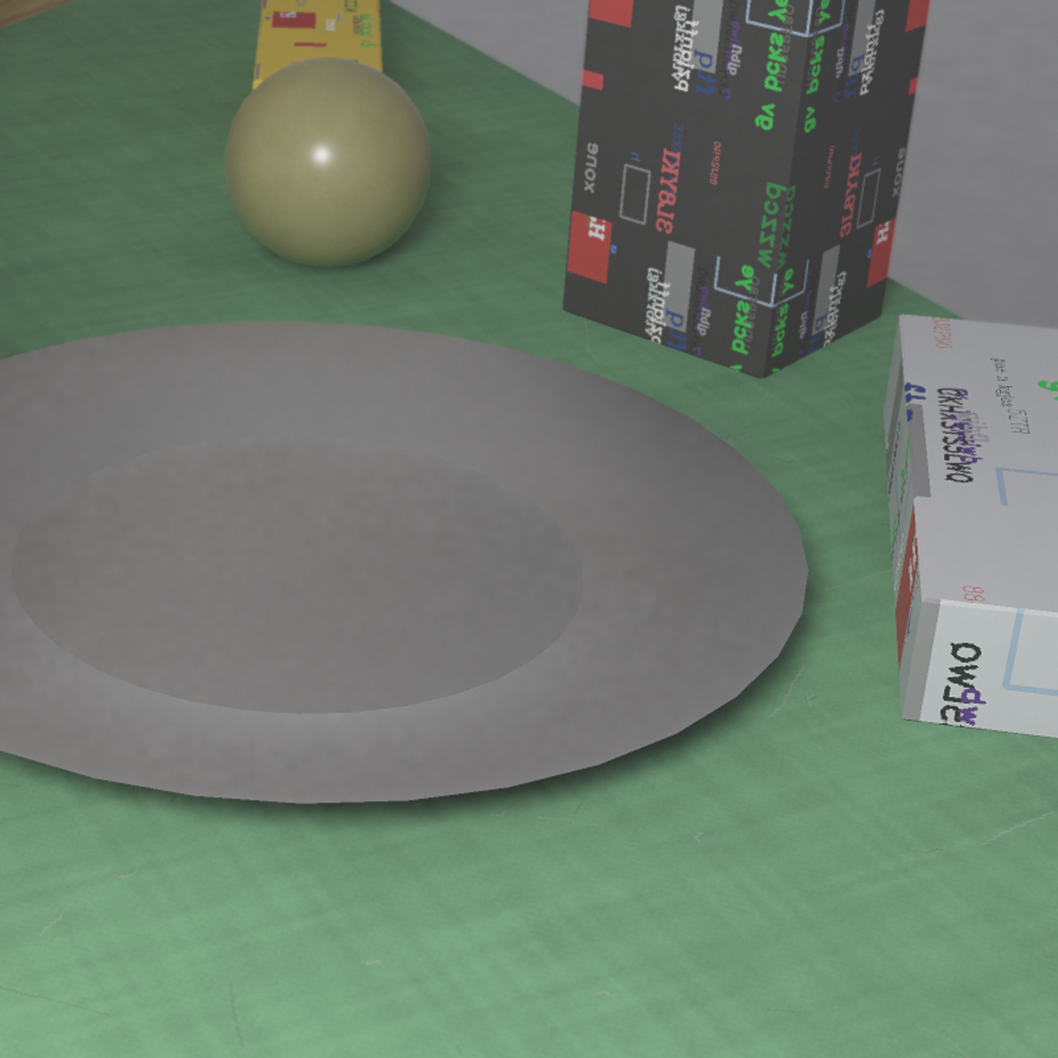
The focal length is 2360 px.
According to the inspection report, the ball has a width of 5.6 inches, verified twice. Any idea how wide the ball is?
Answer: 5.6 inches.
